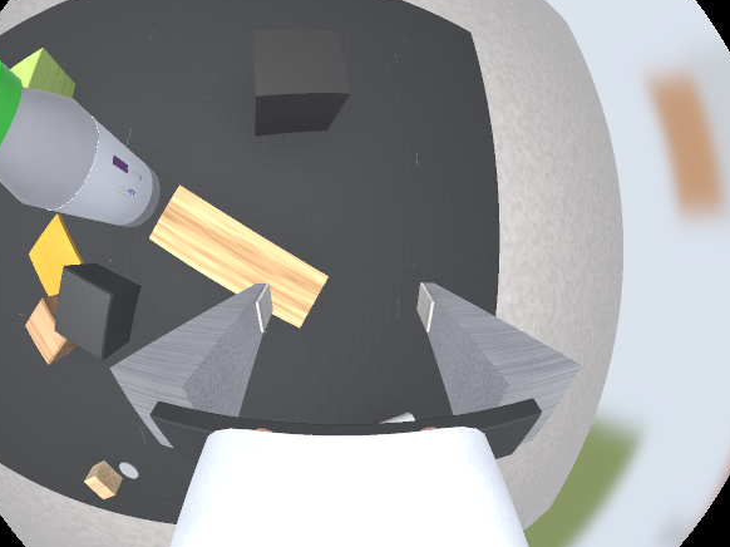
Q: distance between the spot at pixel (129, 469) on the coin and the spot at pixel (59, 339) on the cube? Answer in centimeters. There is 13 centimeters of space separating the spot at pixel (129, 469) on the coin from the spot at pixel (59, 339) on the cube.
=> 13
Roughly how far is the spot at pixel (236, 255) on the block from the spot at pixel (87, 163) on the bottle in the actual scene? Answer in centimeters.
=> 9.3
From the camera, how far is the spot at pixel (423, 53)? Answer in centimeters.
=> 19.5
